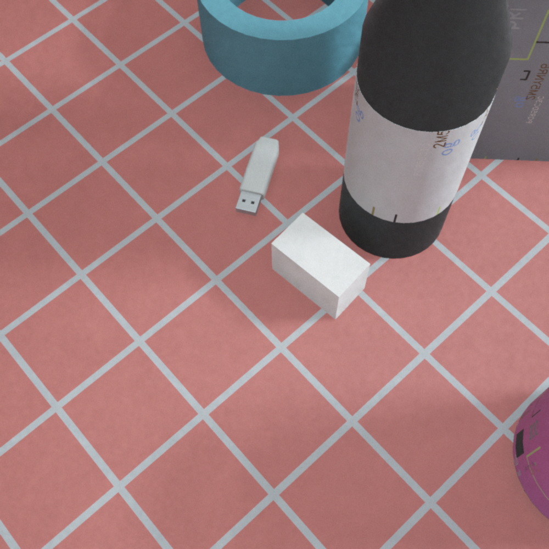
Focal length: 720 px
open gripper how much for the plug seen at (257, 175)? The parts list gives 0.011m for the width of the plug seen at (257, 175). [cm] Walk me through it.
Actual size = 1.1 cm (given)
There's nothing to calculate: the width is 1.1 cm.
